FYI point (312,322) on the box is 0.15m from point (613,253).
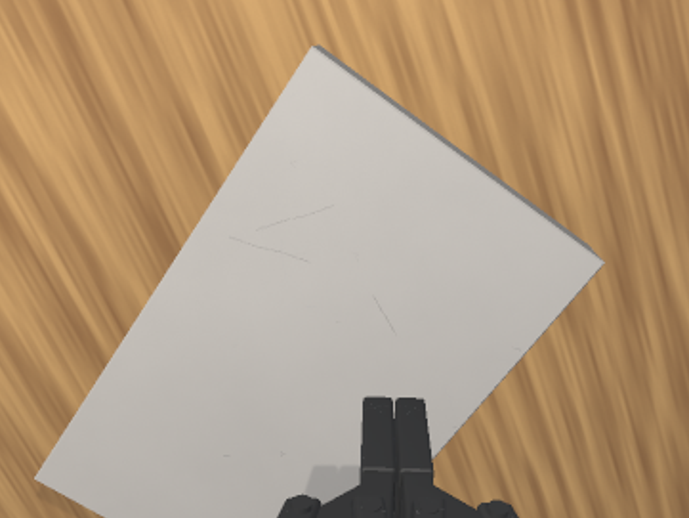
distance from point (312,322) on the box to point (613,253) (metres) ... 0.15
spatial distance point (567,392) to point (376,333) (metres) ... 0.11
